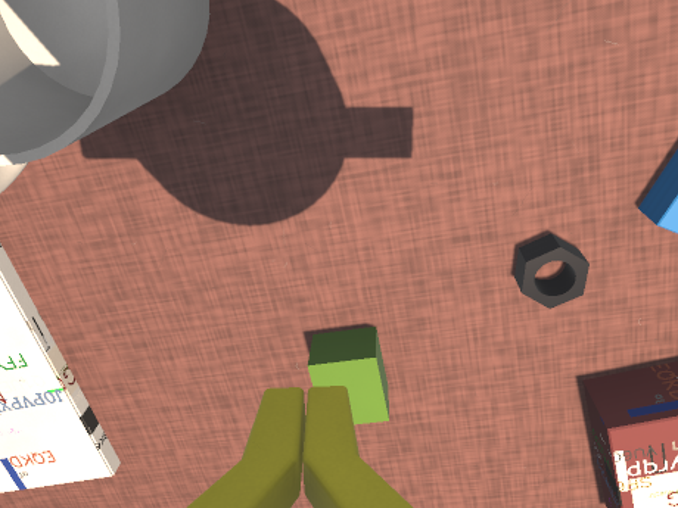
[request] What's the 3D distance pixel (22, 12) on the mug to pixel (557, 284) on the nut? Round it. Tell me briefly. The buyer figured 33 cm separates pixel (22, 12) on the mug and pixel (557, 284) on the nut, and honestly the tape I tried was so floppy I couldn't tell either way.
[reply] Straight line: 24 cm.
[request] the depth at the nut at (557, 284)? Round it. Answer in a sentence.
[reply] It's roughly 24 cm from the lens.
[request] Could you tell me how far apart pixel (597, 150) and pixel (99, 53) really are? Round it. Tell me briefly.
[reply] Roughly 20 cm in a straight line.
